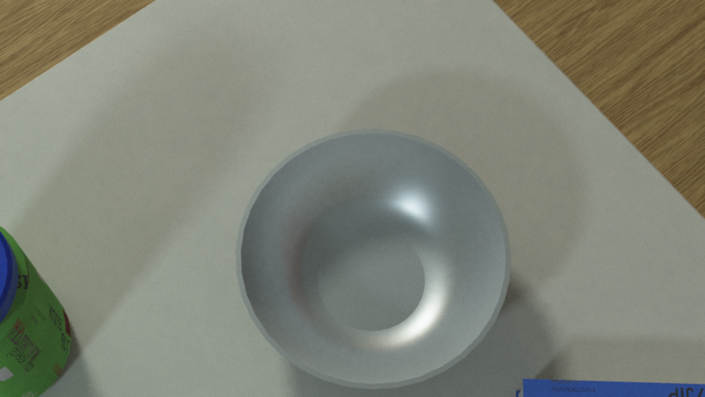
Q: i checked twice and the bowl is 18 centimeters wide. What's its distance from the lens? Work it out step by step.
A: Physical span ≈ 18.0 cm (as stated)
Edge pixels: (236, 245), (509, 272)
Span in the image = sqrt((509 - 236)^2 + (272 - 245)^2) = 274 px
Focal length ≈ 1190 px
Depth = focal length * physical span / span in the image = 1190 * 18.0 / 274 = 78.2 cm
